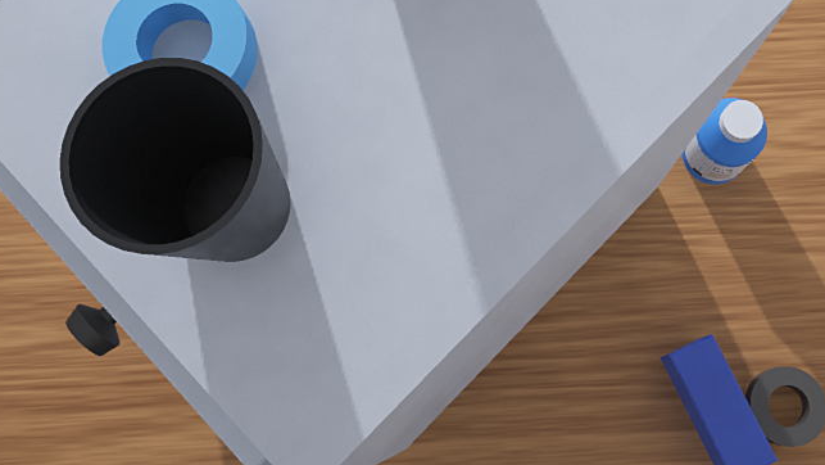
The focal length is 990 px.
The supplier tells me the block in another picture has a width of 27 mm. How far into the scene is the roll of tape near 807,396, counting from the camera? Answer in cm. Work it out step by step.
True size ≈ 5.6 cm
Edge pixels: (758, 421), (821, 388)
Apparent size = √((821 − 758)² + (421 − 388)²) = 71 px
Distance = focal length × true size ÷ apparent size = 990 × 5.6 ÷ 71 = 78.1 cm
